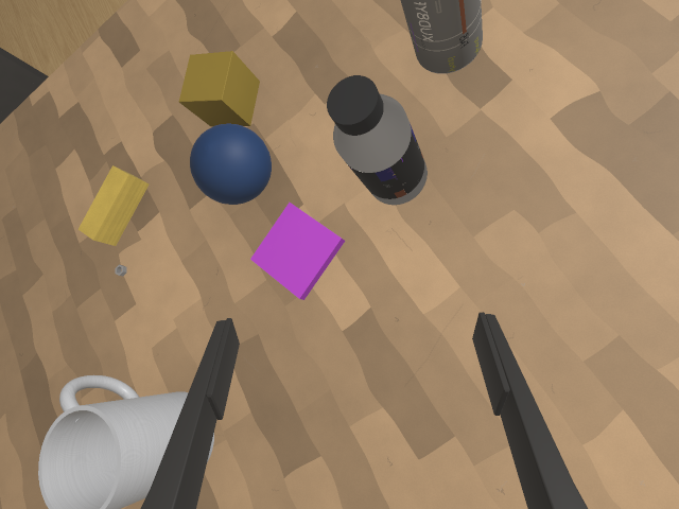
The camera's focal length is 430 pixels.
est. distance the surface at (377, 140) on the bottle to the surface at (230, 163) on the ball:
131 mm
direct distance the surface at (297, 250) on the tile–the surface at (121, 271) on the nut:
191 mm
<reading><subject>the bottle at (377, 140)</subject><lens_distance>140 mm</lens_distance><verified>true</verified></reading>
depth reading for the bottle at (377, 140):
140 mm
